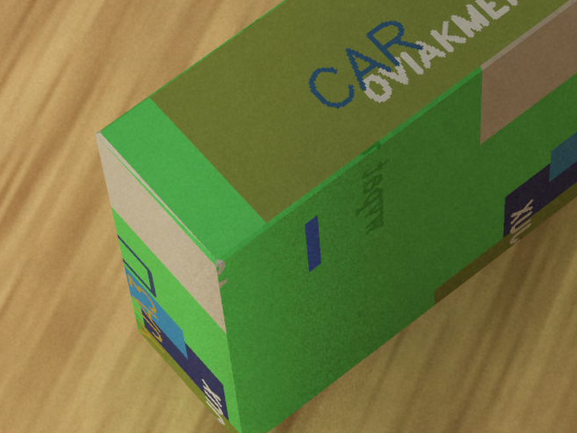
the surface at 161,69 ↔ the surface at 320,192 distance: 13.6 cm
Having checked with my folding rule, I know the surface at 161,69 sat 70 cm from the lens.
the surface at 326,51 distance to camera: 58.6 cm
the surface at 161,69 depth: 70 cm
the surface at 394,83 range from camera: 58.2 cm
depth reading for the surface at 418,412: 65.2 cm
